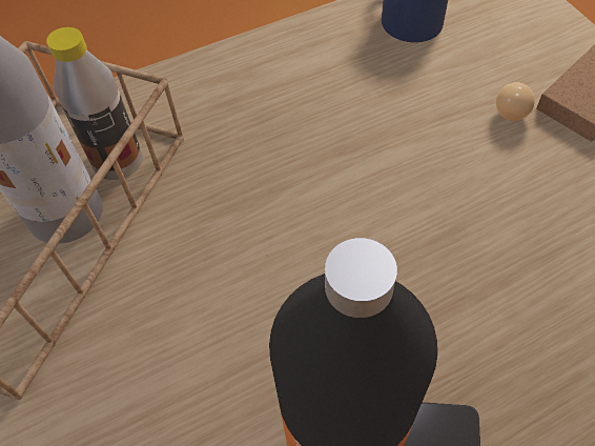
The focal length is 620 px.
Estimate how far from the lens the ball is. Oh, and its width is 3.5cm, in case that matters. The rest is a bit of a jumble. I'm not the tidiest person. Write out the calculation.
Real size ≈ 3.5 cm (as stated)
Opposite edges: (496, 101), (534, 101)
Size in pixels = 534 - 496 = 38 px
Depth = focal length × real size / size in pixels = 620 × 3.5 / 38 = 57.1 cm
